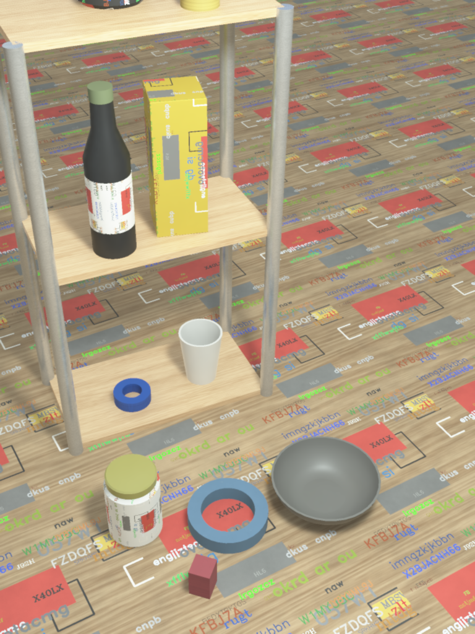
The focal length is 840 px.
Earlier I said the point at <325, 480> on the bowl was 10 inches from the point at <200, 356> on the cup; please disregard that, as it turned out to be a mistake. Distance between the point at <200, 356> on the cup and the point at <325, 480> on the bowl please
11 inches
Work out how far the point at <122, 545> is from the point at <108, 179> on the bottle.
20 inches
